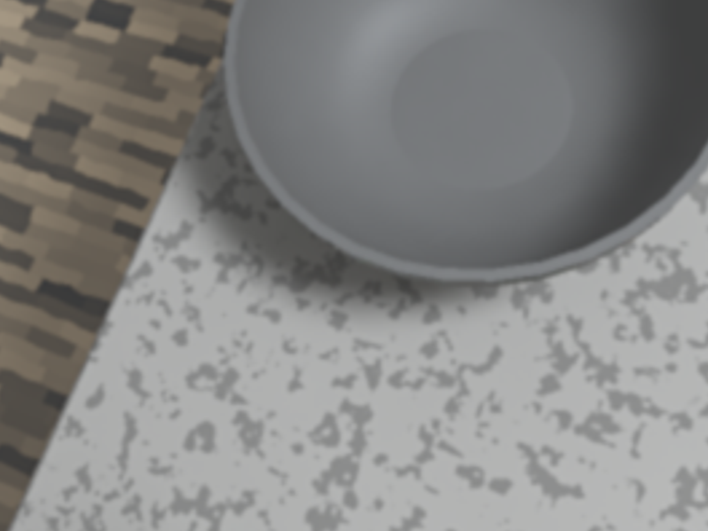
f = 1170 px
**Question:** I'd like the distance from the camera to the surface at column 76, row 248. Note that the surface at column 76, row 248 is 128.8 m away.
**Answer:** 128.8 m can't be right. It looks like about 128.8 centimetres.

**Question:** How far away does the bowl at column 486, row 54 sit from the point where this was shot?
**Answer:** 36.8 centimetres.

